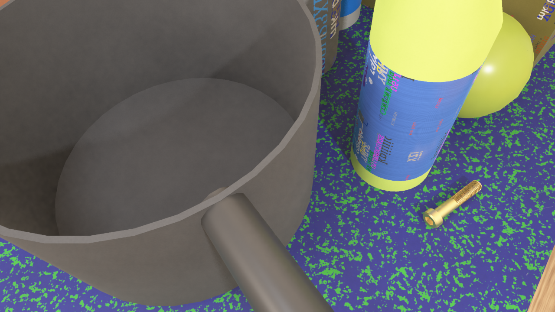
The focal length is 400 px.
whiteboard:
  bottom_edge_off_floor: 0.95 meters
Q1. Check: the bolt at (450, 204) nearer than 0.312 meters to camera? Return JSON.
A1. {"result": true}

